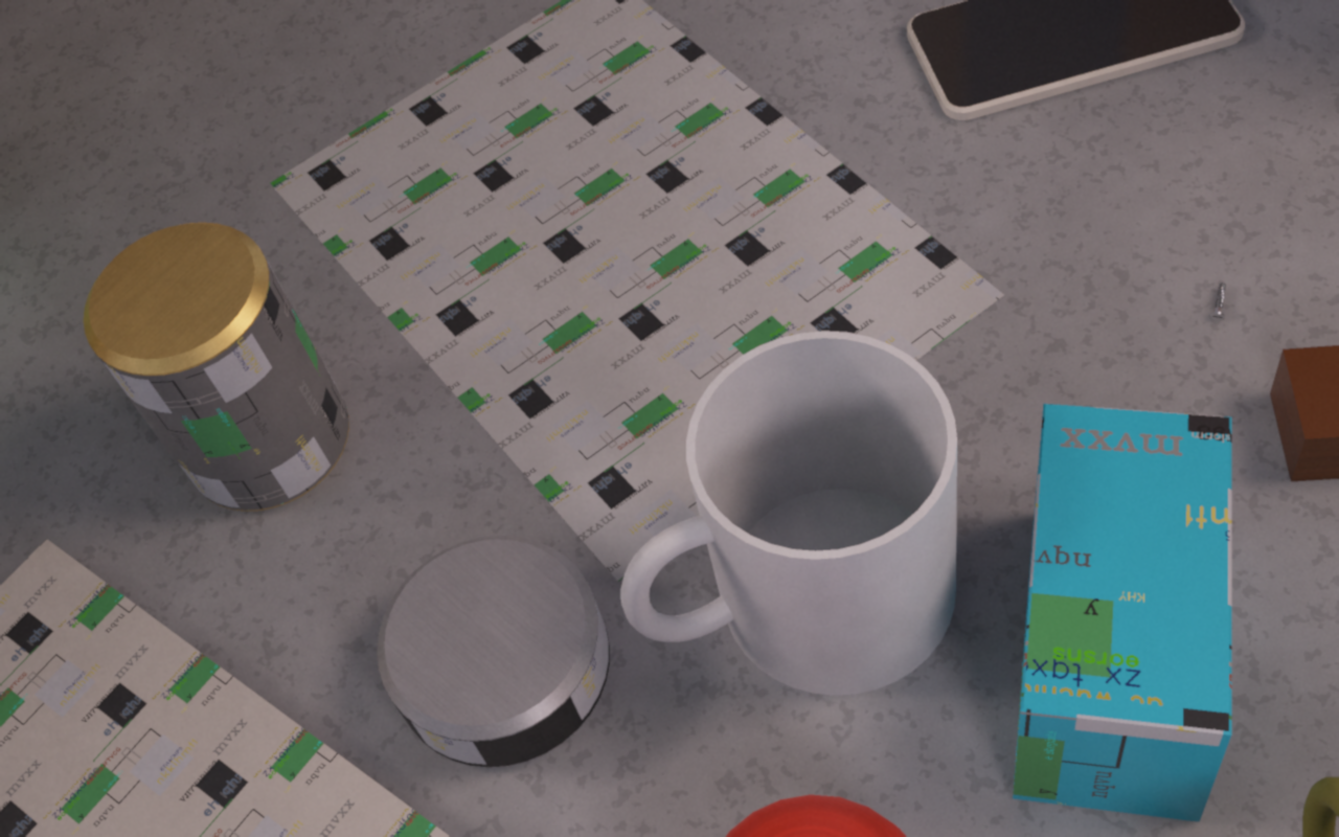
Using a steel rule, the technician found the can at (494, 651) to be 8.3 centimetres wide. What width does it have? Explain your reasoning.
Actual span: about 8.3 cm (your figure)
There's nothing to calculate: the width is 8.3 cm.
